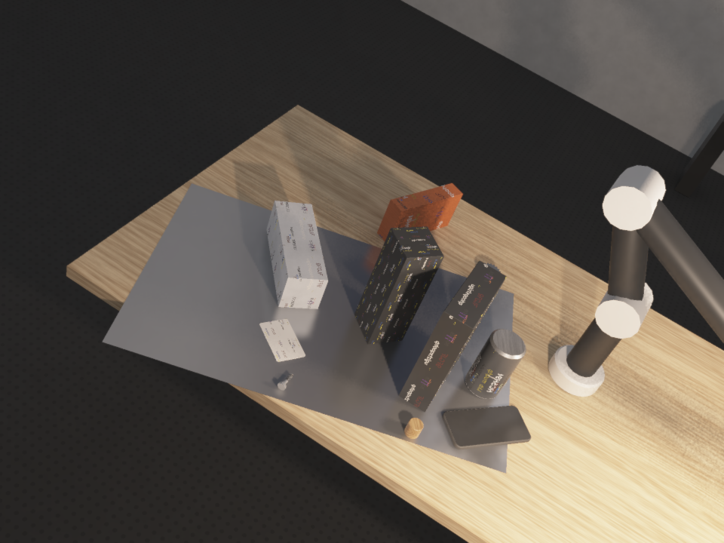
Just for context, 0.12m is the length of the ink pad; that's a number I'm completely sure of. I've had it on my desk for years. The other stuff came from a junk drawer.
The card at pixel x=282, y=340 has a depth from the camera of 1.4m.
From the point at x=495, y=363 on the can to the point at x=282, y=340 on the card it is 0.37m.
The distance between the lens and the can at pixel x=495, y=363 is 1.37m.
